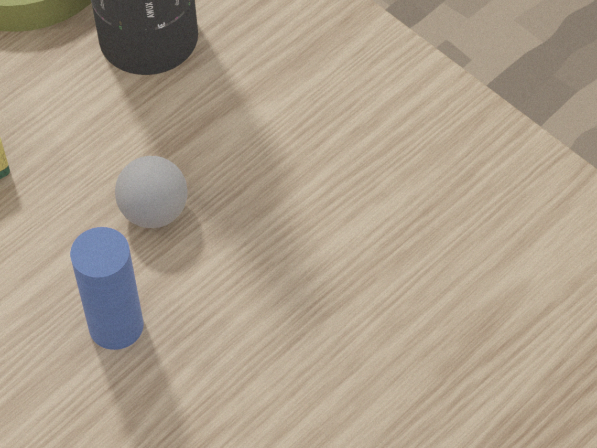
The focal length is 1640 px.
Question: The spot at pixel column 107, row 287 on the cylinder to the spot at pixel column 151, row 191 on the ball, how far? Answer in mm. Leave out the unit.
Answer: 82

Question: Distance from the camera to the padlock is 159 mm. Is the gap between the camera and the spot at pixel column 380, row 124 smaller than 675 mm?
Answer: no

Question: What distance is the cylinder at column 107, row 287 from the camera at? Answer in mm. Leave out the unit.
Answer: 815

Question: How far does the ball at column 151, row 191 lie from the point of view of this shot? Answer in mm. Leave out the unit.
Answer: 879

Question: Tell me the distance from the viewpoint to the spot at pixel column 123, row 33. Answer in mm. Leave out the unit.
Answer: 937

